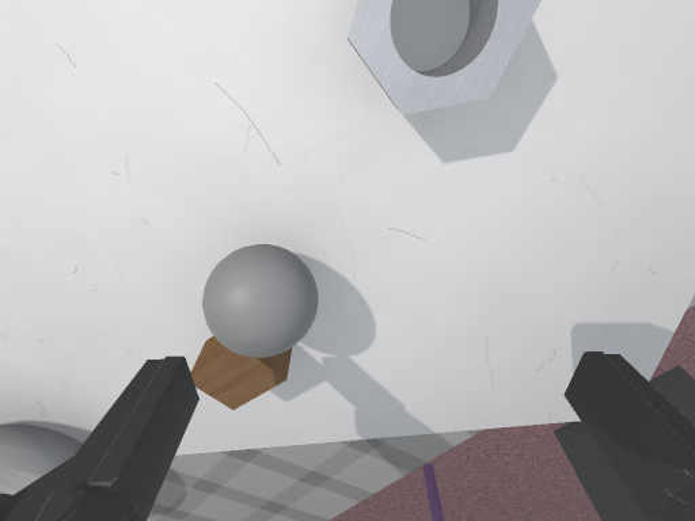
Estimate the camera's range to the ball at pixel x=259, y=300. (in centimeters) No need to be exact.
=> 10 centimetres.
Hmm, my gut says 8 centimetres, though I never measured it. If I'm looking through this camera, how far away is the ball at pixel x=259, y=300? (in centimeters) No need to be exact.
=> 10 centimetres.
